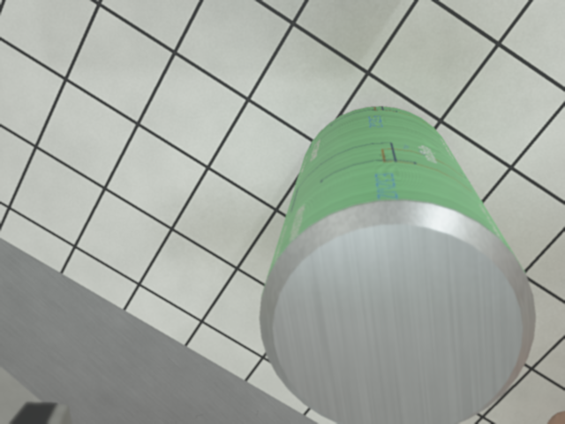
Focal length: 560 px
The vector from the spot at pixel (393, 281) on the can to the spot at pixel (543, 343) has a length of 17.5 centimeters.
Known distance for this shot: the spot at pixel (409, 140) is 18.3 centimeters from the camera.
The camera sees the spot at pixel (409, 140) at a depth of 18.3 centimeters.
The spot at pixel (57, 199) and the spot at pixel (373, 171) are 18.4 centimeters apart.
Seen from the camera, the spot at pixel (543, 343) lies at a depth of 27.3 centimeters.
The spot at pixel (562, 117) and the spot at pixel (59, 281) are 25.3 centimeters apart.
